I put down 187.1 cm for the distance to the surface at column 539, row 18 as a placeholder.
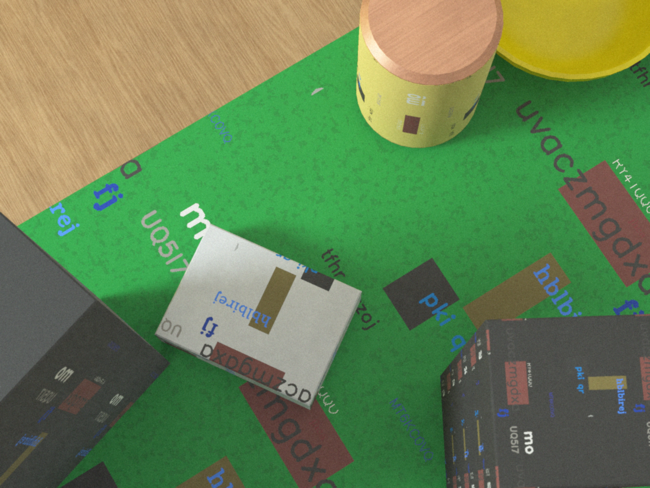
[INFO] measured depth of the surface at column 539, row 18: 68 cm
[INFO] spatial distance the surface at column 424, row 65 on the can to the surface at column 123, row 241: 21.3 cm
